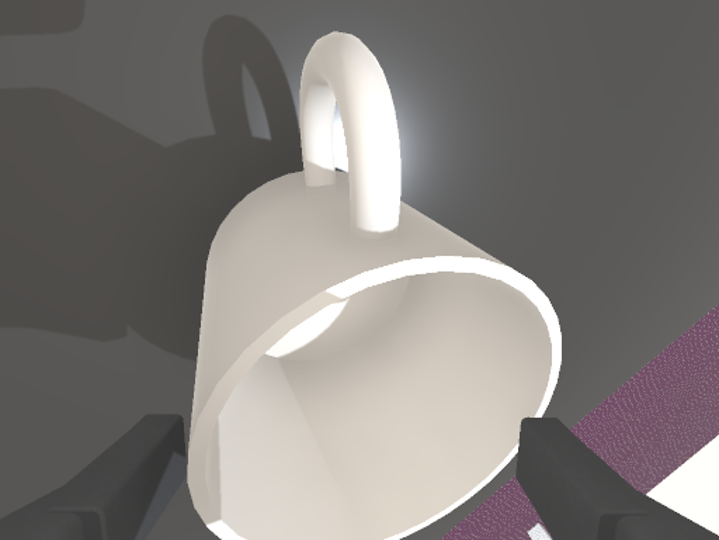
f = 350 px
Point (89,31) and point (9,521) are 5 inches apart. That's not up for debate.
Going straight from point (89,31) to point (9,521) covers 5 inches.
